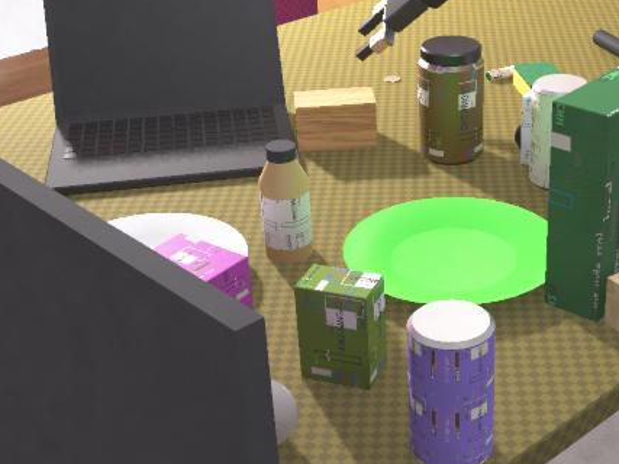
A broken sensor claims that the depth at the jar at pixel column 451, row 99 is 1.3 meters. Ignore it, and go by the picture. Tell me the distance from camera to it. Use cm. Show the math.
Actual size ≈ 15.3 cm
Edges: (450, 35), (450, 164)
Size in pixels = 164 − 35 = 129 px
Focal length ≈ 1120 px
Distance from the camera = focal length × actual size ÷ size in pixels = 1120 × 15.3 ÷ 129 = 132.8 cm
